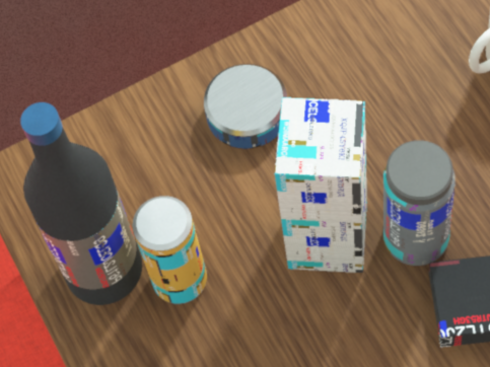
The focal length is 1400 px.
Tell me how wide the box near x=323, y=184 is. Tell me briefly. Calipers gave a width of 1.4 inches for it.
Based on your figure, 1.4 inches.
